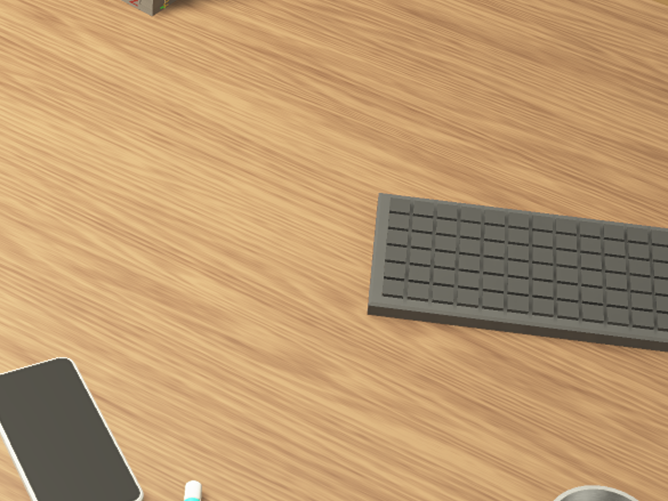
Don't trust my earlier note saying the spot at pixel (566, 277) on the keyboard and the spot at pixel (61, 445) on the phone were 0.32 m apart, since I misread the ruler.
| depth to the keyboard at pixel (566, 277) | 1.38 m. |
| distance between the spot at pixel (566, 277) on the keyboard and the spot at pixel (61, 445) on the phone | 0.42 m. |
